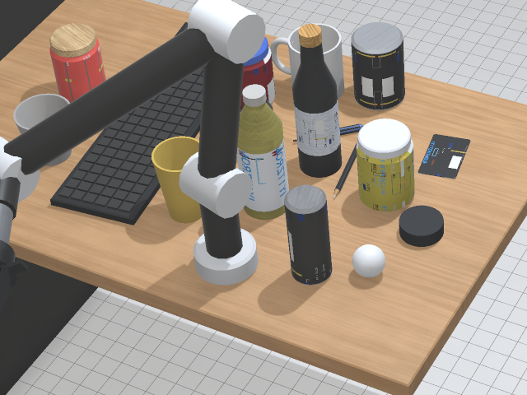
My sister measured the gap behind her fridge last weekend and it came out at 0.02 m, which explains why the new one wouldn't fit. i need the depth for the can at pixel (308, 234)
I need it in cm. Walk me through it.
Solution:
Actual span ≈ 5.2 cm
Edges: (288, 236), (329, 233)
Span in pixels = sqrt((329 - 288)^2 + (236 - 233)^2) = 41 px
Focal length ≈ 1600 px
Depth = focal length * actual span / span in pixels = 1600 * 5.2 / 41 = 202.9 cm
